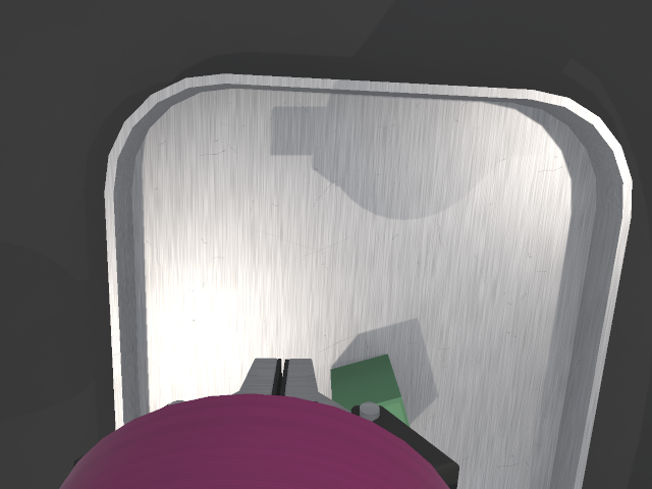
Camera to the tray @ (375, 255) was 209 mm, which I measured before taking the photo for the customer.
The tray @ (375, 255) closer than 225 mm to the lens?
Yes
